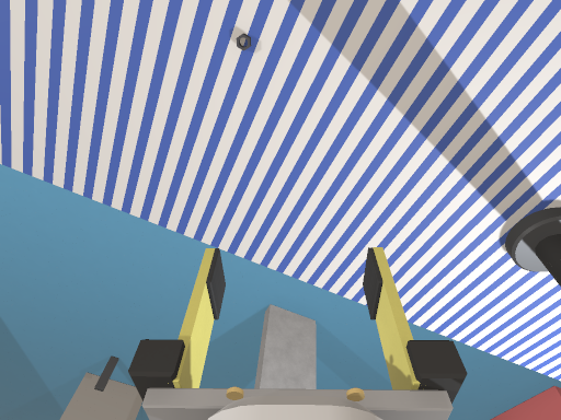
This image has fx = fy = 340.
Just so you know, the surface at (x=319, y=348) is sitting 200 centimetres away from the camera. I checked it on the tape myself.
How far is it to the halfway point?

It works out to 100 centimetres.

